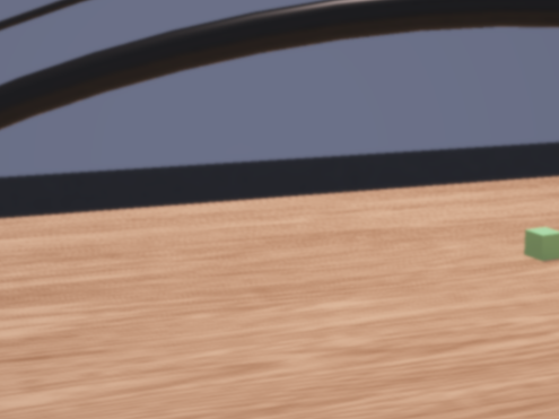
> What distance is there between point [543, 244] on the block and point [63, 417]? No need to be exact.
Just about 37 cm.
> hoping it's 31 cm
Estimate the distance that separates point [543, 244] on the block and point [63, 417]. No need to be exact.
I'd say 37 cm.
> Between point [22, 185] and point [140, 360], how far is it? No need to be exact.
I get 410 cm.
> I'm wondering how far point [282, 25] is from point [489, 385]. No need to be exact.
Estimated: 25 cm.
